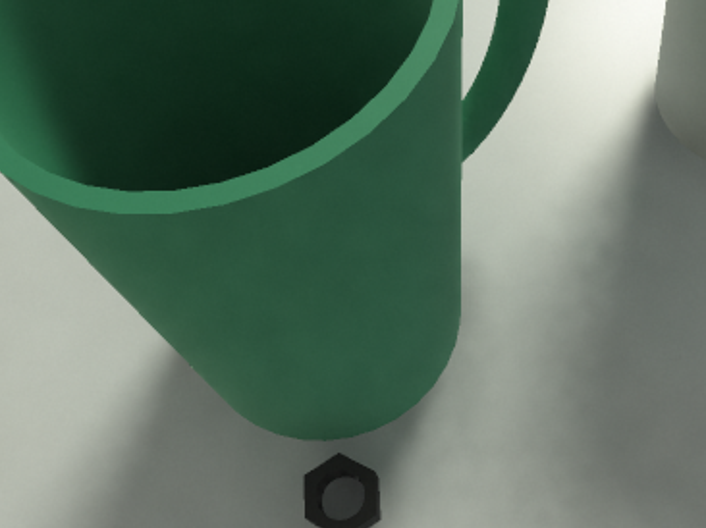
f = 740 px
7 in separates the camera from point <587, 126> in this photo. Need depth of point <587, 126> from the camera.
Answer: 7 in
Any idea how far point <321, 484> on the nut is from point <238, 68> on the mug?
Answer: 3.1 in
